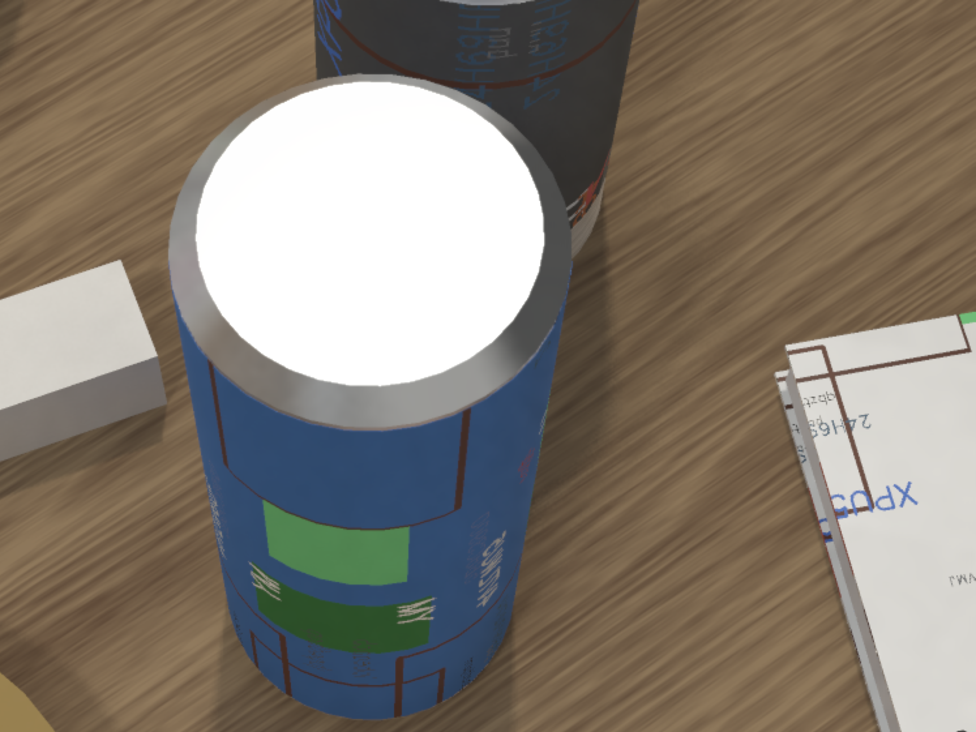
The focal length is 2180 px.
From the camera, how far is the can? 274 mm
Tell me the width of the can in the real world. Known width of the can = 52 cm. 52 cm can't be right. It looks like about 52 mm.
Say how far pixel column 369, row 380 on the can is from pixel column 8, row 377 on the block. 143 mm
